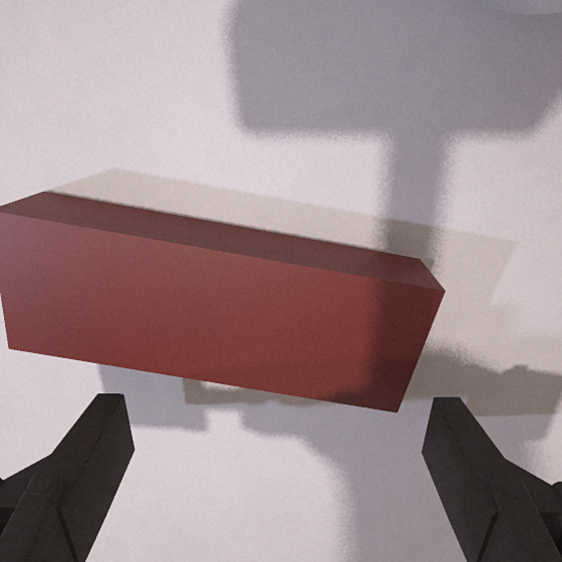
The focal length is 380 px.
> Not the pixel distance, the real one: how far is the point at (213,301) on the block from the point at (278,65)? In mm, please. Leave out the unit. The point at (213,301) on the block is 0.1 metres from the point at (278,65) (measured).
100
